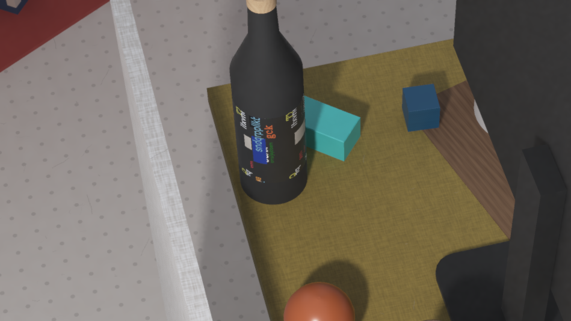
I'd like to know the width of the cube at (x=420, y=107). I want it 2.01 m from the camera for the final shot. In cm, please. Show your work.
Distance ≈ 186.8 cm
Endpoints: (403, 110), (438, 105)
Apparent size = √((438 − 403)² + (110 − 105)²) = 35 px
Focal length ≈ 1640 px
Real size = distance × apparent size ÷ focal length = 186.8 × 35 ÷ 1640 = 4.0 cm
